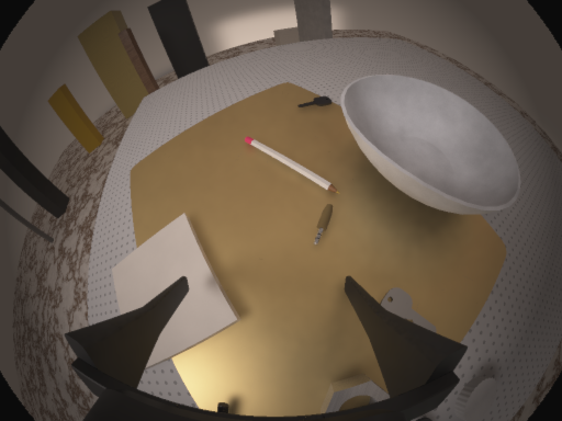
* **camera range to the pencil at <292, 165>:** 19 cm.
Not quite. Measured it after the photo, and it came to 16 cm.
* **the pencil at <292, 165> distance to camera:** 16 cm.
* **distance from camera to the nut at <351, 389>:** 7 cm.
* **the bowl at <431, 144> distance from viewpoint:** 16 cm.
